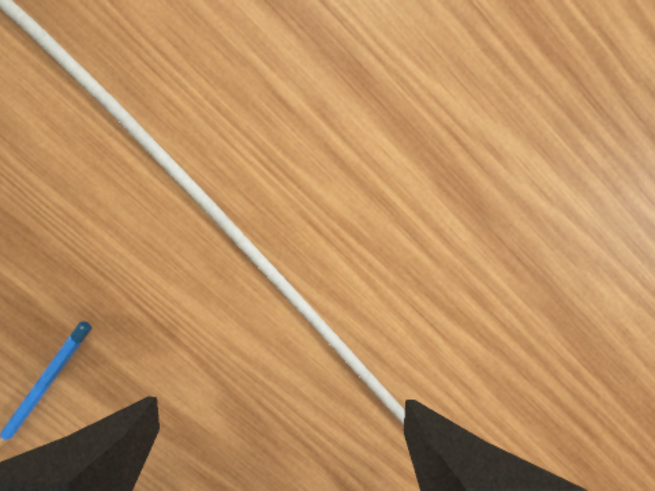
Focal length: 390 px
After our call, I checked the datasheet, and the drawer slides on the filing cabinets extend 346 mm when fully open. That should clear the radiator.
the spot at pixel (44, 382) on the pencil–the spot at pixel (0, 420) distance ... 46 mm.
